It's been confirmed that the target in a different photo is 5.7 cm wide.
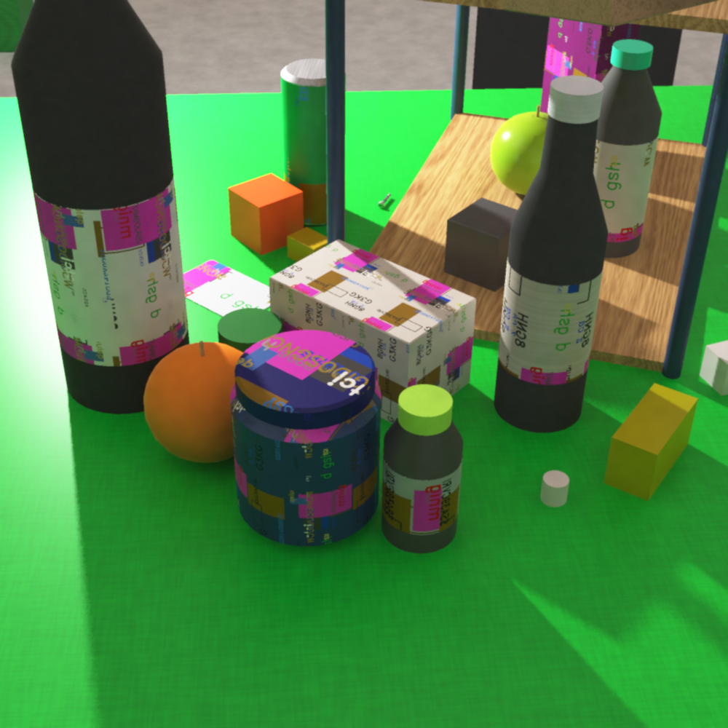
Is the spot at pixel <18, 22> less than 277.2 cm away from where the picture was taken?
no

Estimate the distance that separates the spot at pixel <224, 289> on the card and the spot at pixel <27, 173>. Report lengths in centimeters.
Looks like 29 cm.

